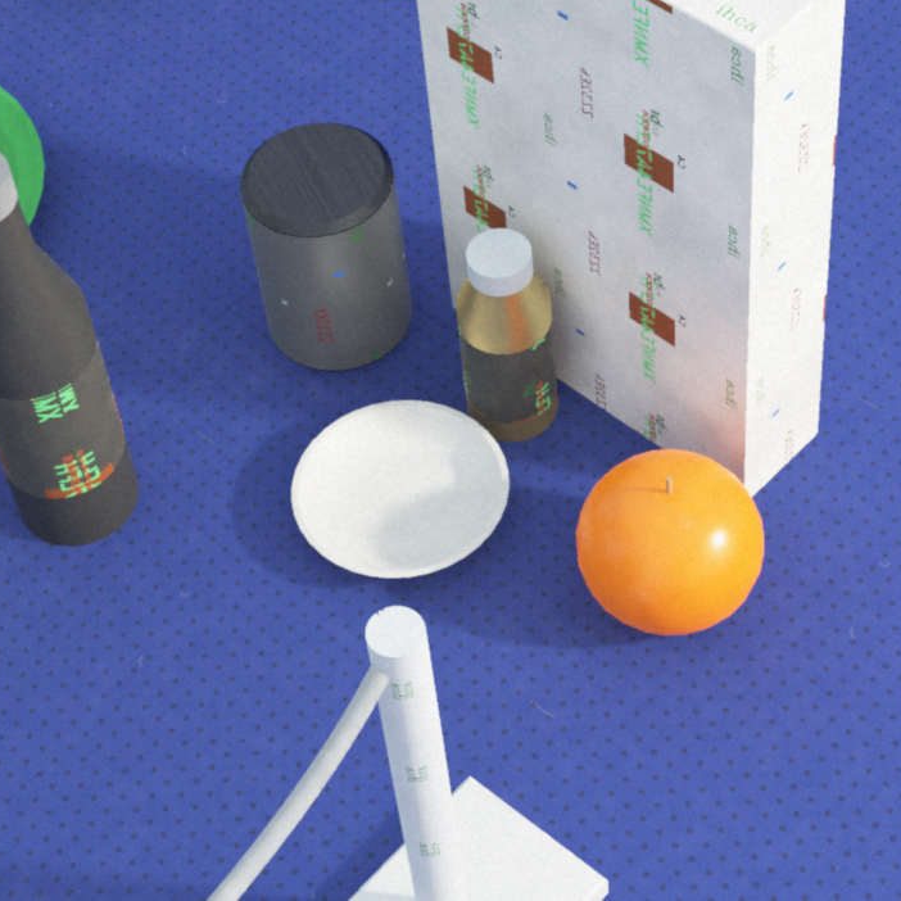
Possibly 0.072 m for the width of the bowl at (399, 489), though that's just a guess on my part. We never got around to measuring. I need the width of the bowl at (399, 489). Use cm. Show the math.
Depth ~ 118.3 cm
Opposite edges: (293, 489), (508, 489)
Size in the image = 508 - 293 = 215 px
Focal length ~ 2490 px
Physical size = depth * size in the image / focal length = 118.3 * 215 / 2490 = 10.2 cm
